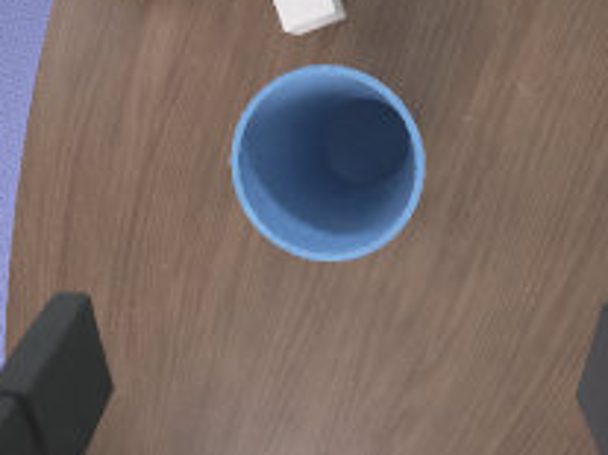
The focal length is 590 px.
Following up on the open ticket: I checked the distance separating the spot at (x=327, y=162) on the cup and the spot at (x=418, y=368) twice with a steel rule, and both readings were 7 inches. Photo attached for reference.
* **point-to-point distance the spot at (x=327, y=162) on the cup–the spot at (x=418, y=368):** 7 inches
